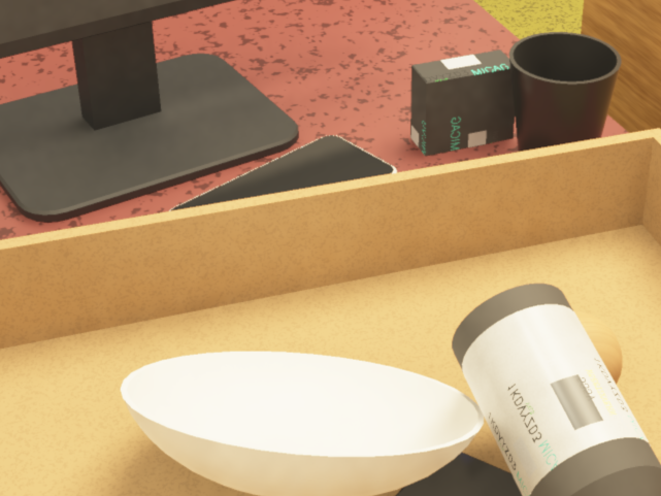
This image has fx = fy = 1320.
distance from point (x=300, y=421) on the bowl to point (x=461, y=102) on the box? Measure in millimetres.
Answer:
324mm.
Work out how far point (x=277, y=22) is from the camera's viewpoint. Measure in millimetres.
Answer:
1194mm.
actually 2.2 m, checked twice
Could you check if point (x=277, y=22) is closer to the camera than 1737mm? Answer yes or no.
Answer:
No.
